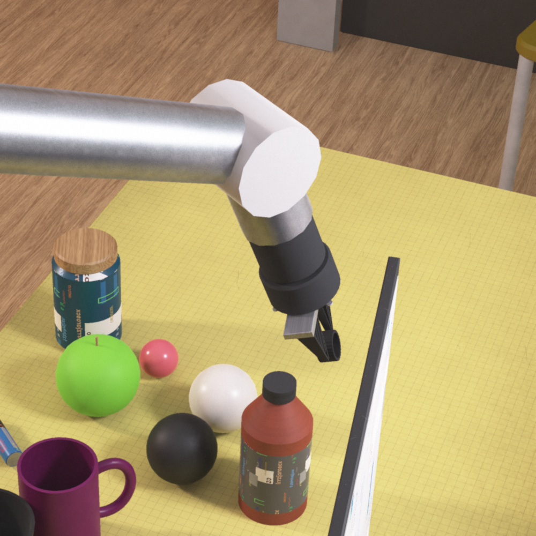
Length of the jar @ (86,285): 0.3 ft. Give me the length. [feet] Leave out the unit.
0.3
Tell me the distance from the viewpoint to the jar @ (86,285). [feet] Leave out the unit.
4.1
